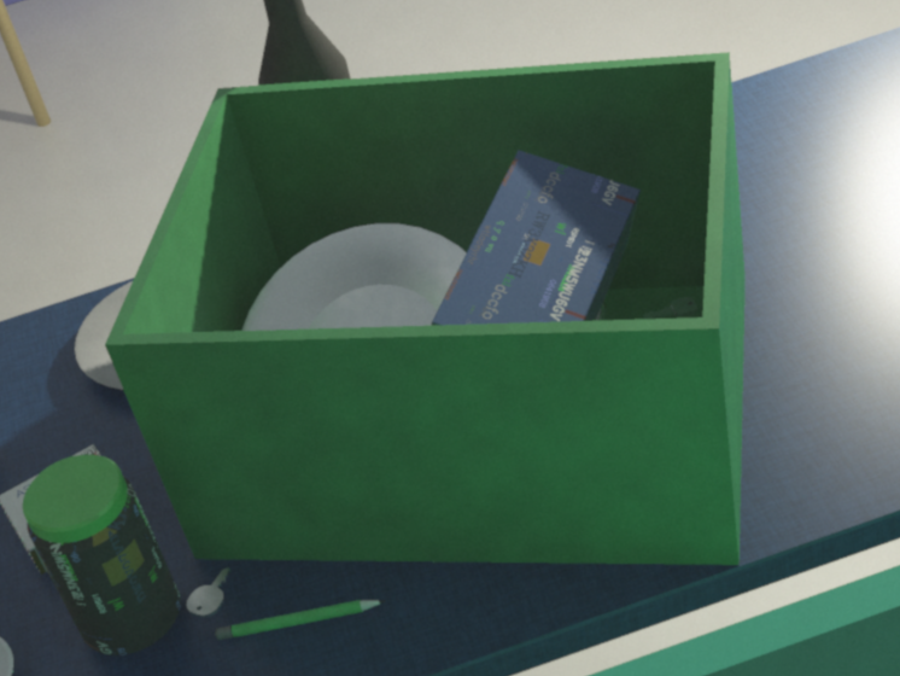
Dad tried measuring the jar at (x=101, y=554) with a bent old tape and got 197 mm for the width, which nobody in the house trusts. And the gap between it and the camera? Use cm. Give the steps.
Physical size ≈ 7.3 cm
Endpoints: (52, 579), (151, 530)
Apparent size = √((151 - 52)² + (579 - 530)²) = 110 px
Focal length ≈ 1610 px
Distance = focal length · physical size / apparent size = 1610 · 7.3 / 110 = 106.8 cm
